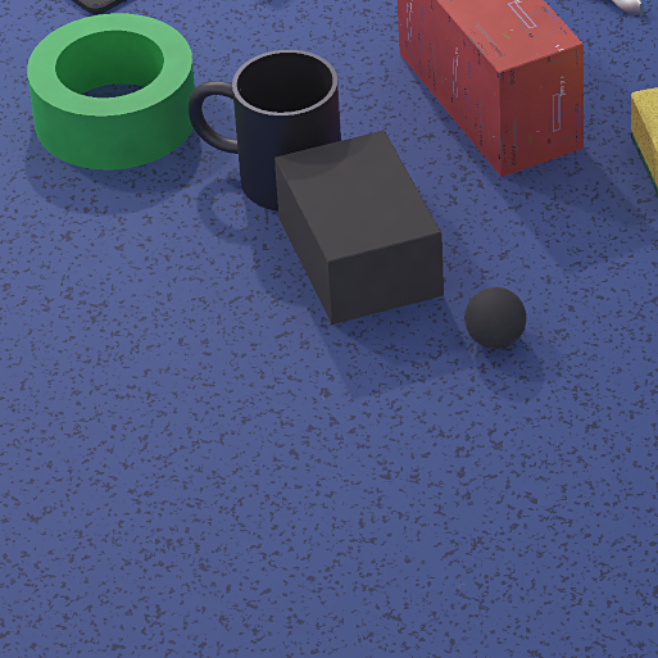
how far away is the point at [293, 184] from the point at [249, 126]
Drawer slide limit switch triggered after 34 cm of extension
6 cm.
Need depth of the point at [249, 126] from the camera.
220 cm.
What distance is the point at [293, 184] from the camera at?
218 cm.
